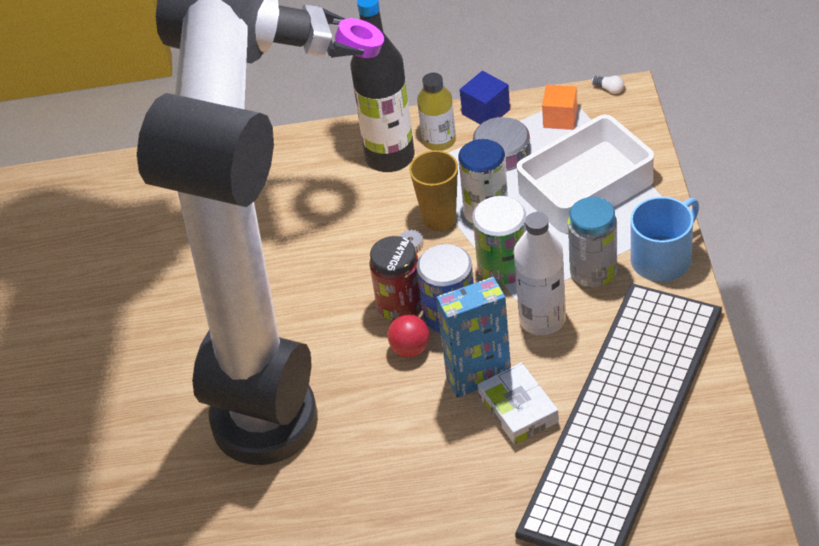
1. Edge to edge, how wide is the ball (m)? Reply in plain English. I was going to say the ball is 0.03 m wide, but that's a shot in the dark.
The true width of the ball is 0.05 m.
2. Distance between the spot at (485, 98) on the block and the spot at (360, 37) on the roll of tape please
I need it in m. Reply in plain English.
Taking depth into account, the spot at (485, 98) on the block and the spot at (360, 37) on the roll of tape are 0.33 m apart.
